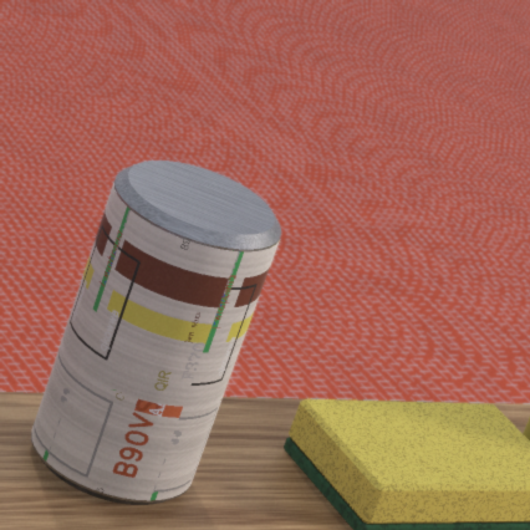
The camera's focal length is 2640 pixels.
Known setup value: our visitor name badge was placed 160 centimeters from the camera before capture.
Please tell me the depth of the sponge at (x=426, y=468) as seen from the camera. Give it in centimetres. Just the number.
110.1

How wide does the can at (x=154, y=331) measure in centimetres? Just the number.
6.5

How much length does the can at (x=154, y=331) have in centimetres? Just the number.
13.3

